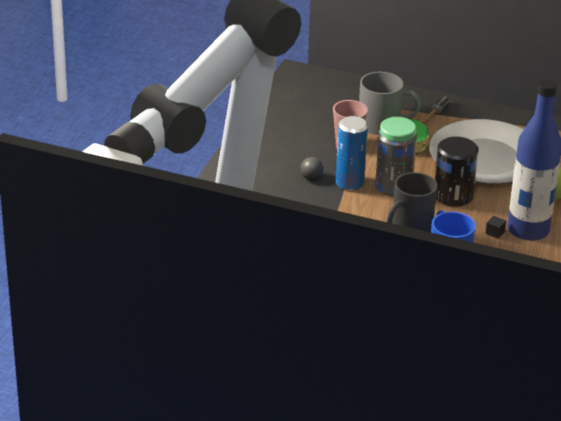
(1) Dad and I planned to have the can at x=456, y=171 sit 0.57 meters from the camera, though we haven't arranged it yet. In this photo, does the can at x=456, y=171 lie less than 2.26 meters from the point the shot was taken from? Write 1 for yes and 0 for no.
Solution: 0
